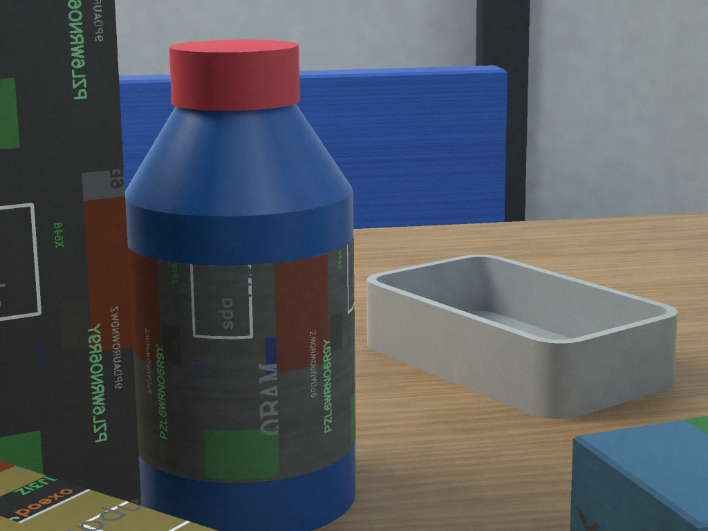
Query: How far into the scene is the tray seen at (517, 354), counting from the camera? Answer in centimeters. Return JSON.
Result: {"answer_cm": 40}
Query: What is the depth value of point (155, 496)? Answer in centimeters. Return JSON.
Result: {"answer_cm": 32.8}
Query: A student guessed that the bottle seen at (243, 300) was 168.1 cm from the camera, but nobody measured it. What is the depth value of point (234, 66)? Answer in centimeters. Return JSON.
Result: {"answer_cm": 30.5}
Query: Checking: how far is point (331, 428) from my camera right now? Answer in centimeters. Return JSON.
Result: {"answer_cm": 32.5}
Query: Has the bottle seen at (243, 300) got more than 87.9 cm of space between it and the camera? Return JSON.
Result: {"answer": false}
